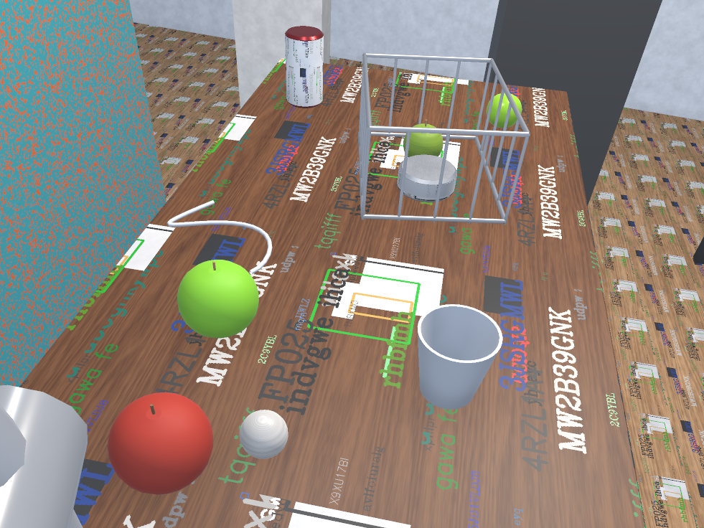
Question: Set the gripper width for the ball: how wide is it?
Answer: 1.6 inches

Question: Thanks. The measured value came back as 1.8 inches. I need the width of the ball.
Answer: 1.8 inches

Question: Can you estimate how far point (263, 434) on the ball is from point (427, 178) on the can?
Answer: 21.7 inches

